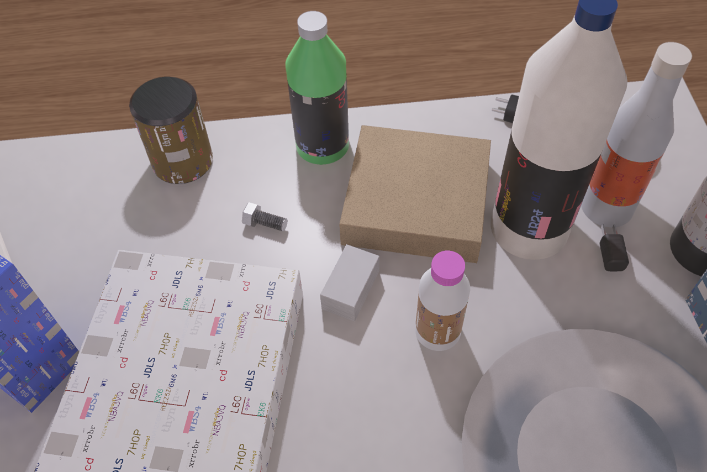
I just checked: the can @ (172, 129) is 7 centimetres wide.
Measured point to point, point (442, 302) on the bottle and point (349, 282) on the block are 12 centimetres apart.
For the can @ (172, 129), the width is 7 centimetres.
